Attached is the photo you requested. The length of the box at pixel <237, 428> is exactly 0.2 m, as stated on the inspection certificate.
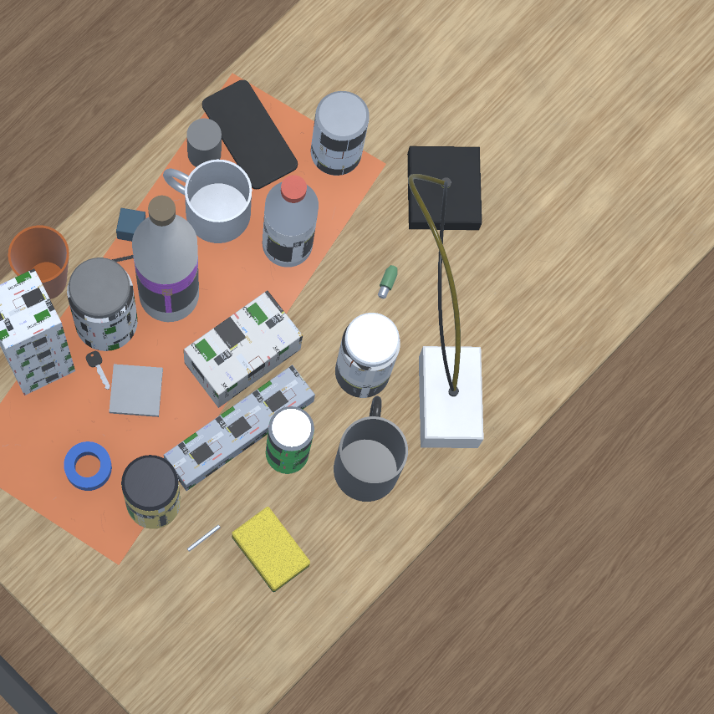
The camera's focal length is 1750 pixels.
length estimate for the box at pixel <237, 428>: 0.2 m
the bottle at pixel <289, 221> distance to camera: 2.2 m
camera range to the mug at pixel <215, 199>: 2.3 m
